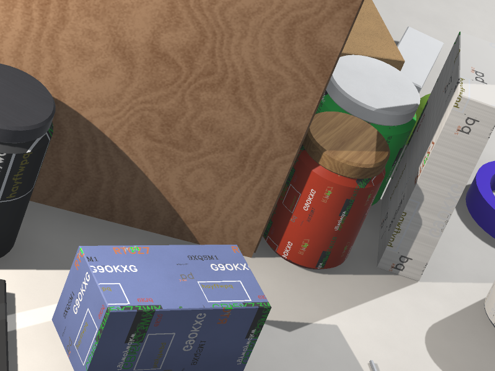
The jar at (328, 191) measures 0.2 feet across.
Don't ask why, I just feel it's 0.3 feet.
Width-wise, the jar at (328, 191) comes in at 0.2 feet.
